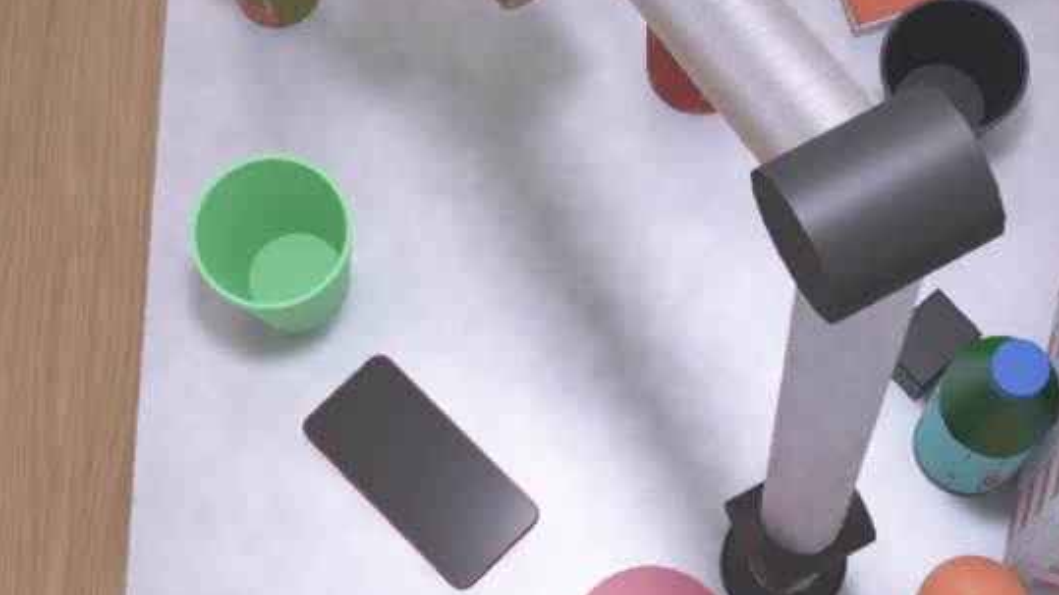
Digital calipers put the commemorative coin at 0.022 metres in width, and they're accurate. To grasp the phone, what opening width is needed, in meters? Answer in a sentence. I'd say 0.07 metres.
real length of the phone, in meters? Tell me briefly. 0.14 metres.
